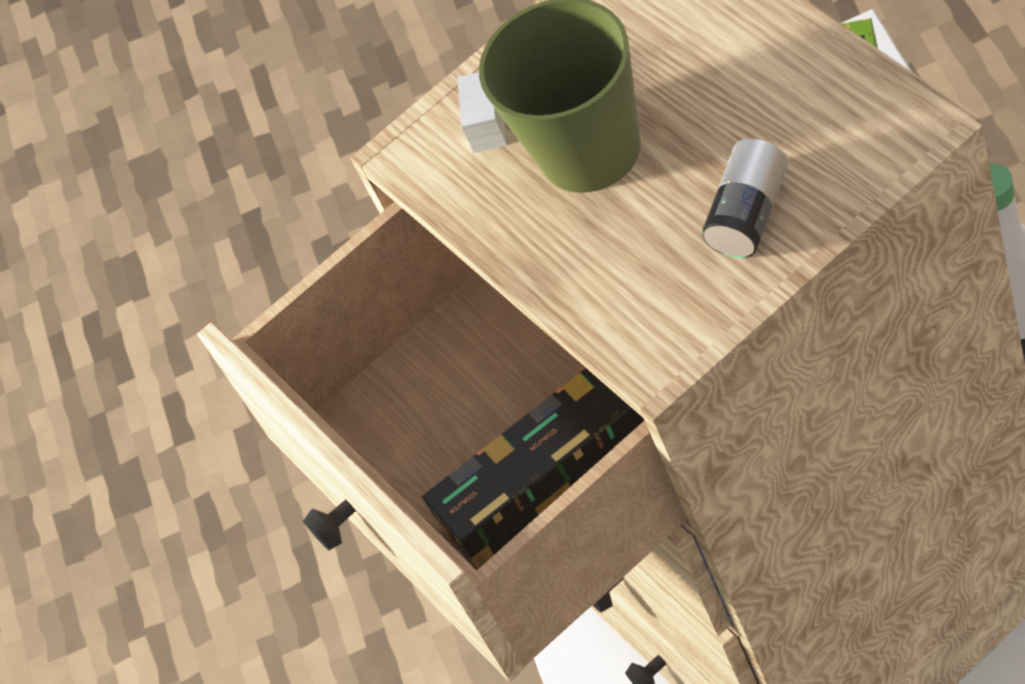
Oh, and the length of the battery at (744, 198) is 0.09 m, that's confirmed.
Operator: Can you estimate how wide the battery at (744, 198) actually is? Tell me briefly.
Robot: 0.04 m wide.
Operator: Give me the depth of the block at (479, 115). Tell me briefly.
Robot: It's 1.91 m away.
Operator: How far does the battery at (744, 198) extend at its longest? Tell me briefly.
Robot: You said it's 0.09 m.
